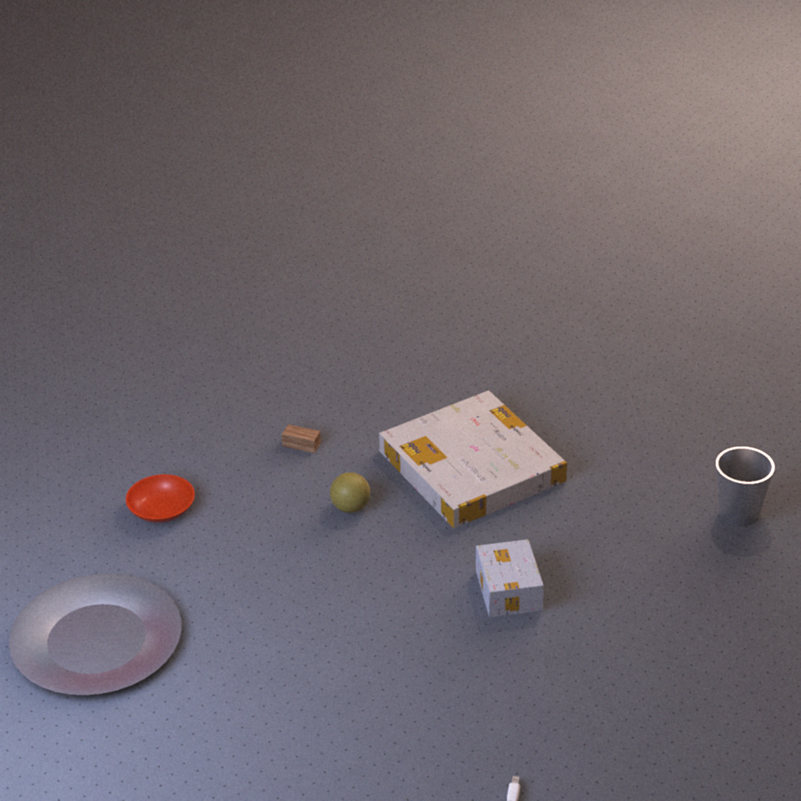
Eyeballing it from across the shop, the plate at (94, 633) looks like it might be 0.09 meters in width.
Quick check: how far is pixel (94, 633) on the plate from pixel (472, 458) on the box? The distance is about 0.61 meters.
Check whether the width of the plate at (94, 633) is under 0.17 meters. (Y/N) N
